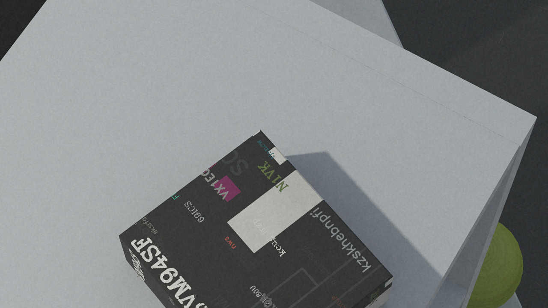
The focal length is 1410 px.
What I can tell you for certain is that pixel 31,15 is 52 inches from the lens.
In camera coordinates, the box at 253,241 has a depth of 24 inches.
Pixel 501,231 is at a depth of 41 inches.
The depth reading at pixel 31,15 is 52 inches.
